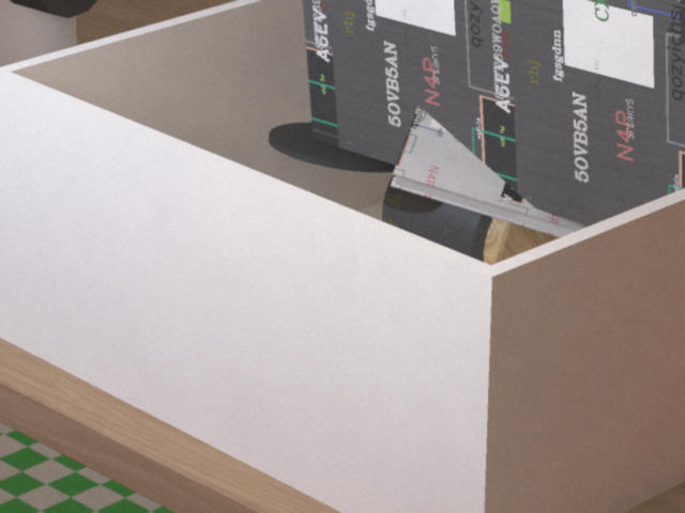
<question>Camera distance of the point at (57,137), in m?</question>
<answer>1.51</answer>
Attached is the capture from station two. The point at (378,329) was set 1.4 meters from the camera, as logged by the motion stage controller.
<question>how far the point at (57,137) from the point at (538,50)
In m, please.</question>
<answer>0.29</answer>
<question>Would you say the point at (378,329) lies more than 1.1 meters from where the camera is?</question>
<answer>Yes</answer>
